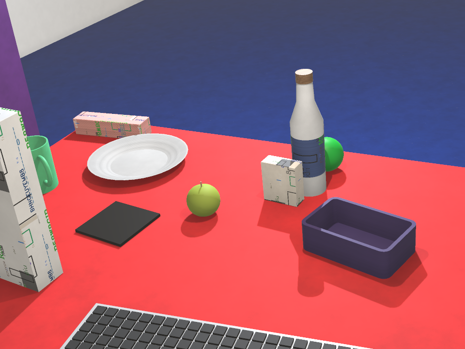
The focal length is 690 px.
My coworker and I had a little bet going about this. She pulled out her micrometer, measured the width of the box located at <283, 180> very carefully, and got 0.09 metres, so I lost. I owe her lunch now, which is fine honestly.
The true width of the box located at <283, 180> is 0.09 metres.
